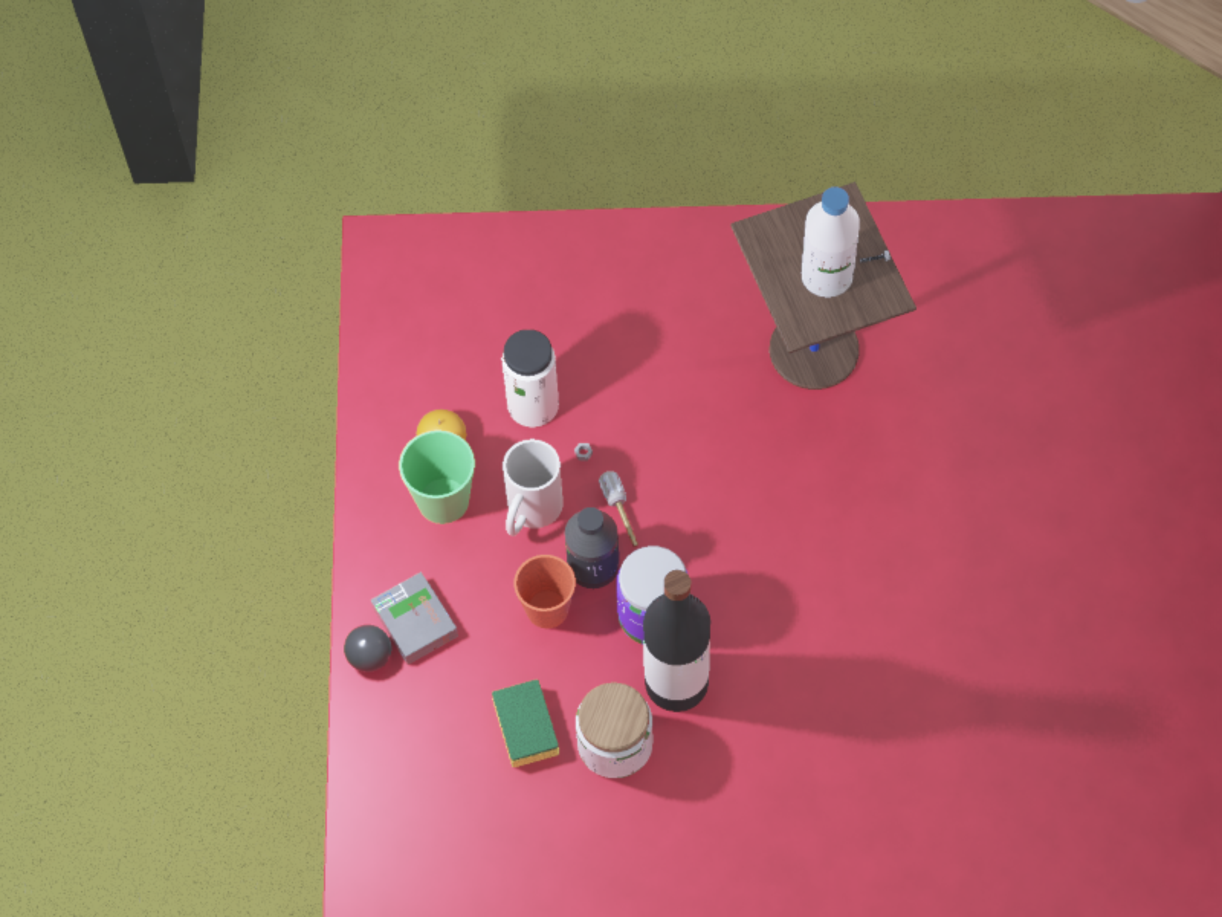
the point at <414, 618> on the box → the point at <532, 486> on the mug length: 0.23 m
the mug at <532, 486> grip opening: 0.07 m
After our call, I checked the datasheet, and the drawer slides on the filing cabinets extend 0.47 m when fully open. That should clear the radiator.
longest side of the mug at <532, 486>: 0.11 m
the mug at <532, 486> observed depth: 3.3 m
